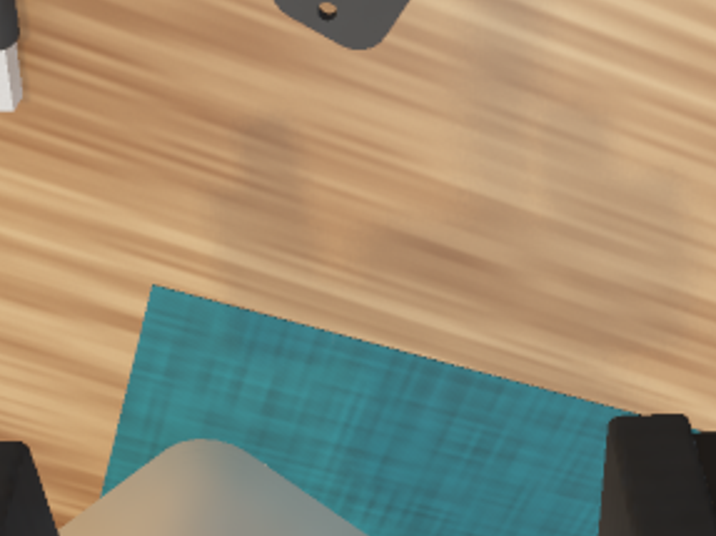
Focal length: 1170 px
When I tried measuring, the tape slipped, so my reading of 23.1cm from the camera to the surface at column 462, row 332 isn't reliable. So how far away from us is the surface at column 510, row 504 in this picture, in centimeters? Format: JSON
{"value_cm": 32.8}
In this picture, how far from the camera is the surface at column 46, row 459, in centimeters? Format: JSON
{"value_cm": 33}
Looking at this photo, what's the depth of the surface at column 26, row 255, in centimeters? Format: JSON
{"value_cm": 28.6}
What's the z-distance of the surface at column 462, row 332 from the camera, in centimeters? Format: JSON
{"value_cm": 29.1}
